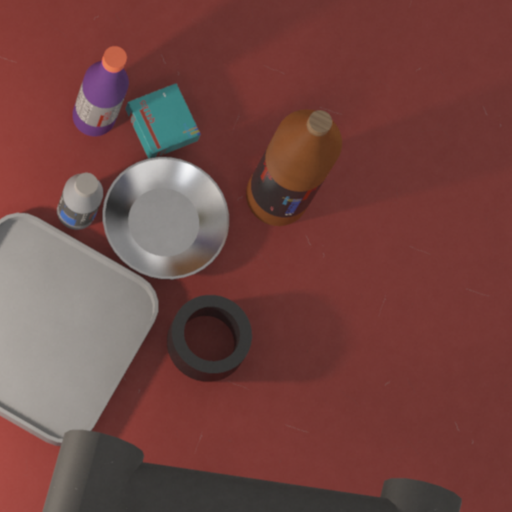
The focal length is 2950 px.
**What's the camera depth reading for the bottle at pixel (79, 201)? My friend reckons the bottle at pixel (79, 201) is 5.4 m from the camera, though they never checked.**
3.92 m

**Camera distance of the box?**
4.05 m

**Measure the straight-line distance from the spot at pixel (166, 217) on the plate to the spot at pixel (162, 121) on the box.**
0.13 m

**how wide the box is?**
0.08 m

